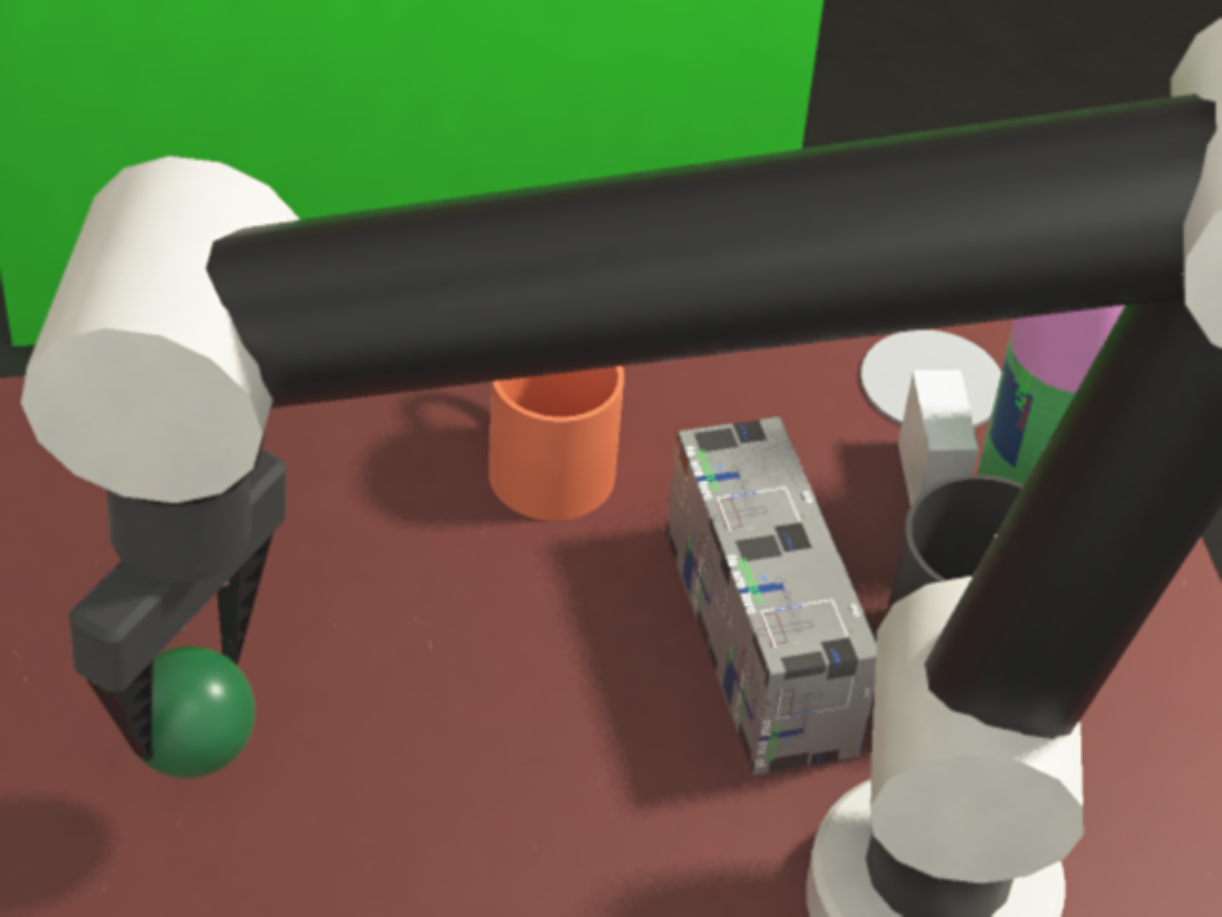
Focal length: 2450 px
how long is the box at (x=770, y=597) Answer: 0.2 meters.
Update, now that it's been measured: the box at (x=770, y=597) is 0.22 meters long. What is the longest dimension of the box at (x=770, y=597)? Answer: 0.22 meters.
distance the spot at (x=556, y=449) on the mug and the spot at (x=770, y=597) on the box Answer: 0.19 meters.
